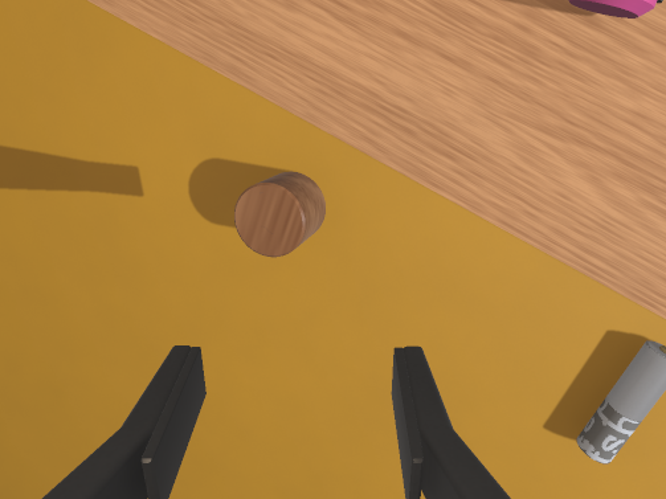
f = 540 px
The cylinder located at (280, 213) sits 0.2 m from the camera.
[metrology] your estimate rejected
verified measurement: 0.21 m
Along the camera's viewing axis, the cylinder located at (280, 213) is 0.21 m out.
